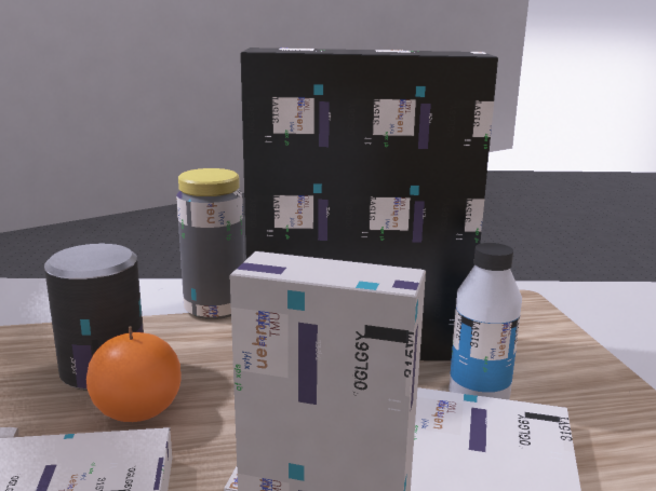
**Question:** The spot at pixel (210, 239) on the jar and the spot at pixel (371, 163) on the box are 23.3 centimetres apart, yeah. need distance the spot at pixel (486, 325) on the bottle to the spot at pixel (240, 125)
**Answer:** 456.8 centimetres.

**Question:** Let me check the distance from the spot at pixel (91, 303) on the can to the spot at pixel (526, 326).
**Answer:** 51.3 centimetres.

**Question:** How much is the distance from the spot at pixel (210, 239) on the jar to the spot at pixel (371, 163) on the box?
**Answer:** 23.3 centimetres.

